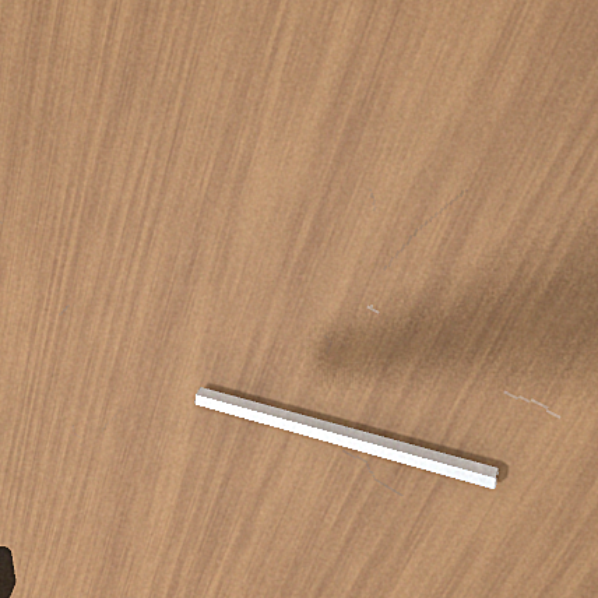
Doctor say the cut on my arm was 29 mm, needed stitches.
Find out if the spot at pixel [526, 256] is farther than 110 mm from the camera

yes

